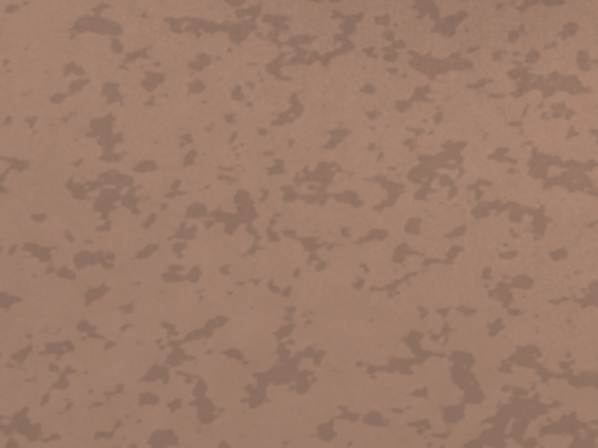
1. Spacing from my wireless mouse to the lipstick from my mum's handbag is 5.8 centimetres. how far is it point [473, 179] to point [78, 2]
5.7 centimetres
